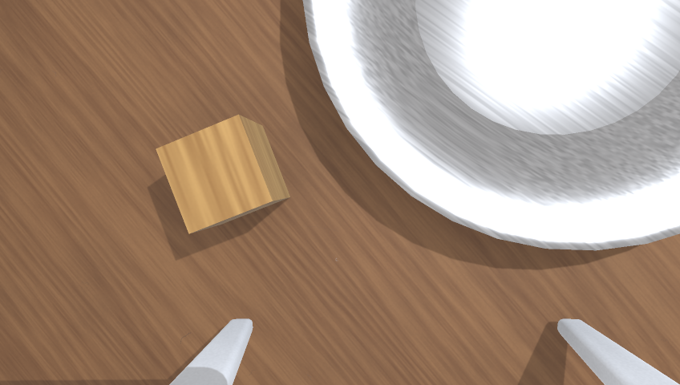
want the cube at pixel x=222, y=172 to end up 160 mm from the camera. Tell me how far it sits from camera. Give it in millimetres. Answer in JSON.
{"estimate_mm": 133}
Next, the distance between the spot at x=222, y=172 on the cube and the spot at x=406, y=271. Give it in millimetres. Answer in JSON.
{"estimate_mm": 74}
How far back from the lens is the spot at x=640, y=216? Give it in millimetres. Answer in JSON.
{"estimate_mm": 133}
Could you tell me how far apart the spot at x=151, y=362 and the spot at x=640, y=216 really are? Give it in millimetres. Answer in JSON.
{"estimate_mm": 177}
